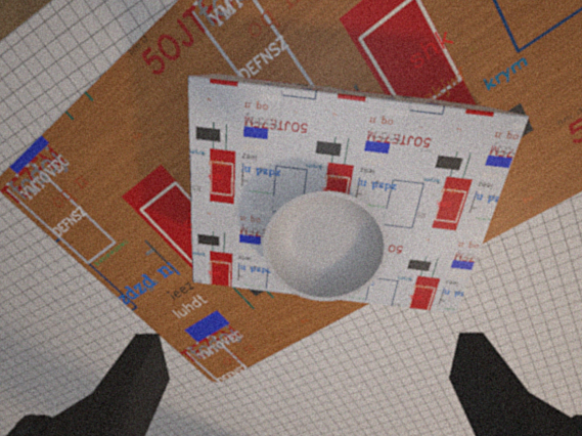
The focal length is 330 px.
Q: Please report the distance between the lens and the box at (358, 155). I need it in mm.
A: 196
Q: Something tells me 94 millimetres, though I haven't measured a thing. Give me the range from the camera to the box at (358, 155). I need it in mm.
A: 196
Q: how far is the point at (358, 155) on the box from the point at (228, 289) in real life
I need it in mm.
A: 194
